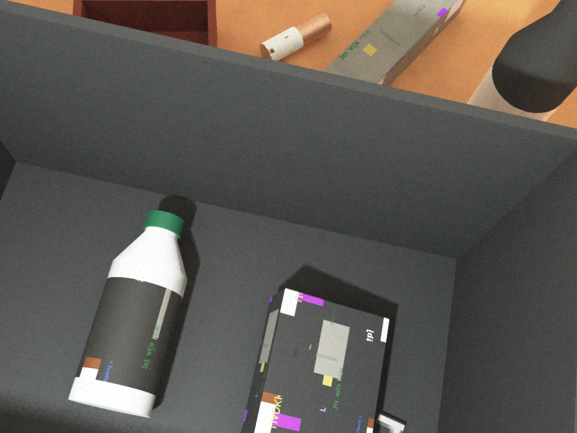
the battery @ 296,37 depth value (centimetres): 60
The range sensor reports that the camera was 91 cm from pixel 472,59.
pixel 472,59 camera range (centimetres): 91
